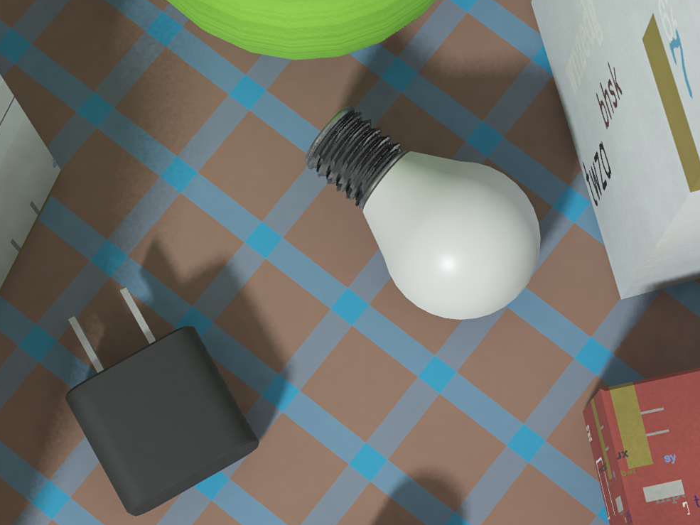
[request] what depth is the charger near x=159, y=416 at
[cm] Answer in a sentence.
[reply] The z-distance from the camera to the charger near x=159, y=416 is 39.3 centimetres.
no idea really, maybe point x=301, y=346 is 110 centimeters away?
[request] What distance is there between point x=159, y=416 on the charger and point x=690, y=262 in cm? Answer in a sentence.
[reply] In the real scene, point x=159, y=416 on the charger and point x=690, y=262 are separated by 11.6 centimetres, point to point.
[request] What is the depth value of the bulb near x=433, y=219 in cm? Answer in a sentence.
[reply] Measured from the camera, the bulb near x=433, y=219 is 38.6 centimetres away.
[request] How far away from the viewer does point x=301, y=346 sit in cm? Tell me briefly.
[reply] The distance from the camera to point x=301, y=346 is 41.4 centimetres.
